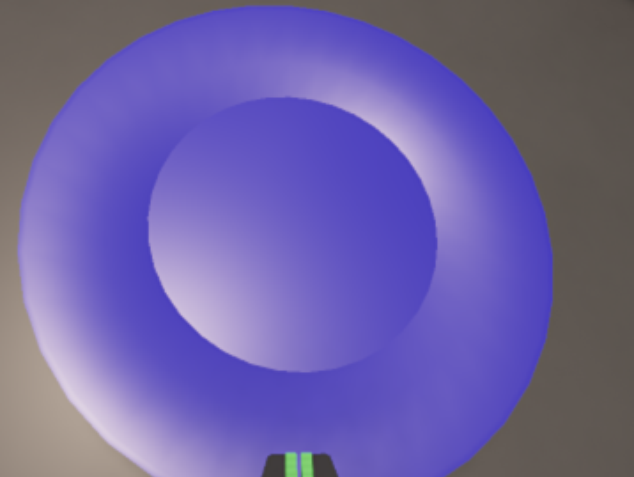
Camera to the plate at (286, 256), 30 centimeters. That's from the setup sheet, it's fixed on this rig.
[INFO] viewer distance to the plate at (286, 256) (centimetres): 30
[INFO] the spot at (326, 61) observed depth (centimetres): 34.4
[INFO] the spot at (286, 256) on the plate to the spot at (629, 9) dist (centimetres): 38.4
